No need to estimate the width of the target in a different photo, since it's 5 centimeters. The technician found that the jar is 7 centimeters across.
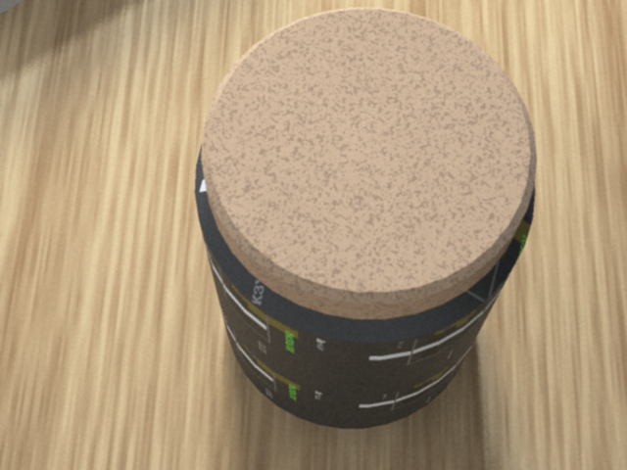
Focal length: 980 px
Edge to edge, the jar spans 7 centimeters.
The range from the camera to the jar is 19 centimeters.
